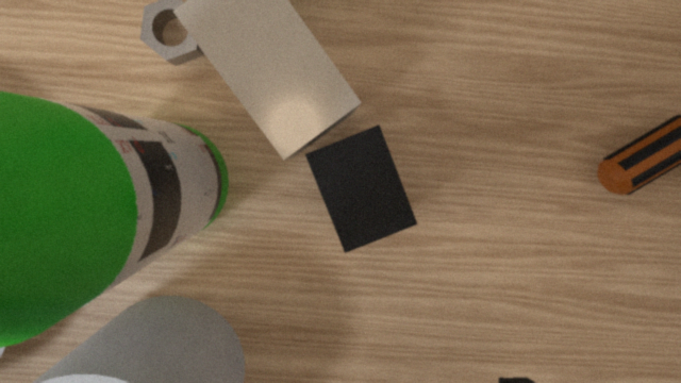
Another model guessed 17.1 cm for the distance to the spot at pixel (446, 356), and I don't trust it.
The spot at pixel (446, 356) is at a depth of 23.4 cm.
